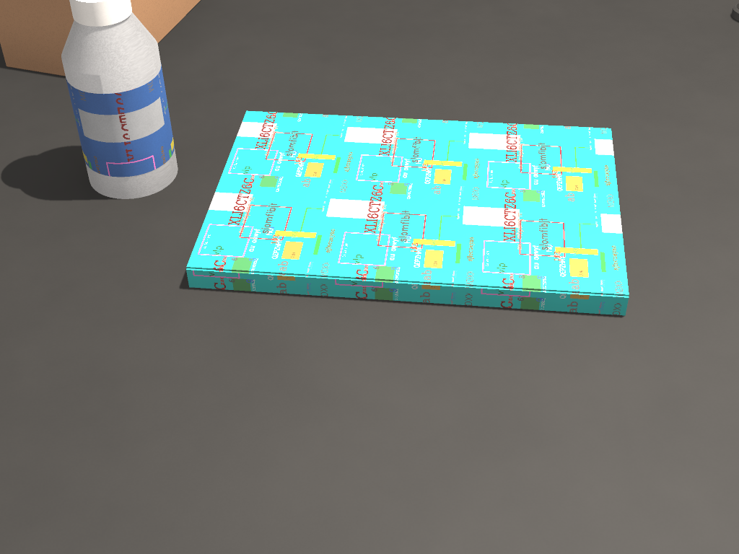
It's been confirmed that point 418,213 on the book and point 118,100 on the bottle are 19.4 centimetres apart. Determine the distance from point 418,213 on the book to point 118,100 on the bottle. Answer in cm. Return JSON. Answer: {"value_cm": 19.4}
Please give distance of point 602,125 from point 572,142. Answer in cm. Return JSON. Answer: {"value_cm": 5.5}
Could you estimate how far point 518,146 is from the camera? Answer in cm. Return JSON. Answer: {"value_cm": 70}
